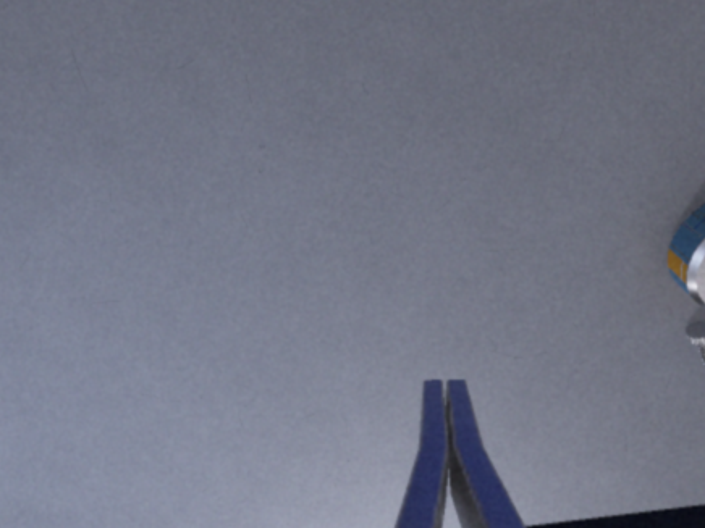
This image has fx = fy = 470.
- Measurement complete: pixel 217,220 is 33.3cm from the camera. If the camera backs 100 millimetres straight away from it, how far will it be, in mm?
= 433
